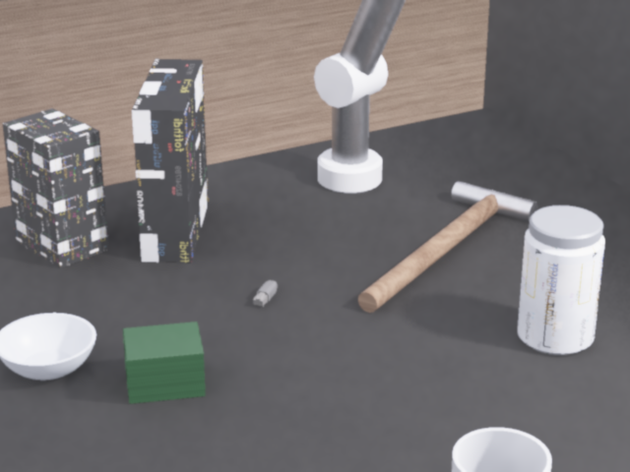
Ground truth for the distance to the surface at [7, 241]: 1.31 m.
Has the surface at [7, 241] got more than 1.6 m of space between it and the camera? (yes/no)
no
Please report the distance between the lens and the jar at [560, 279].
1.09 m
